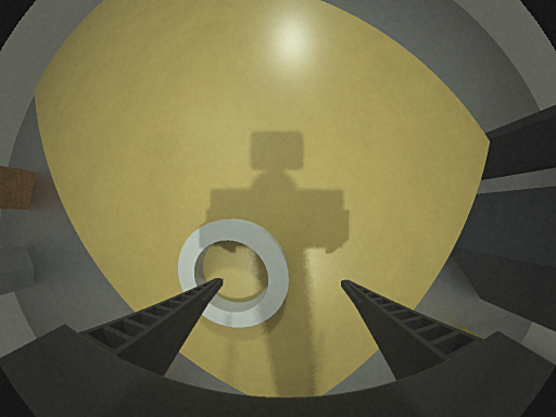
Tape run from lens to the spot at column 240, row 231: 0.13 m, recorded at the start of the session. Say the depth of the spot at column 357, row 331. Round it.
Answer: Roughly 0.14 m
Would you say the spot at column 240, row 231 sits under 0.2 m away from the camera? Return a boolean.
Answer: True
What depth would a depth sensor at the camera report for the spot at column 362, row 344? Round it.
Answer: Roughly 0.14 m
